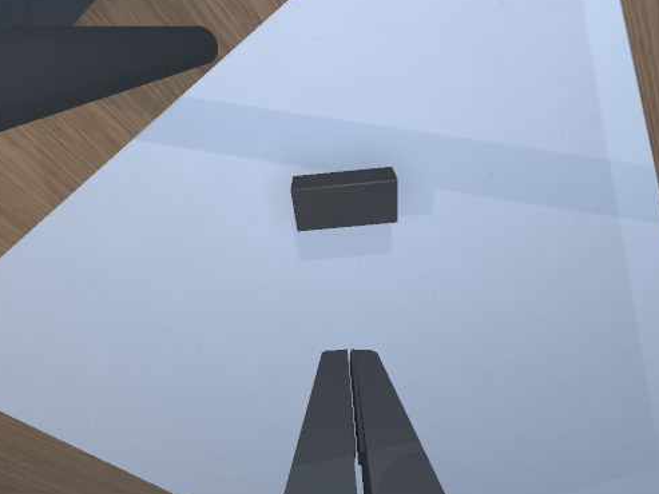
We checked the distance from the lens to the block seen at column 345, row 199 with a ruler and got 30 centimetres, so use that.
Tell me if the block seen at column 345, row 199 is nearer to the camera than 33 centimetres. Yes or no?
yes
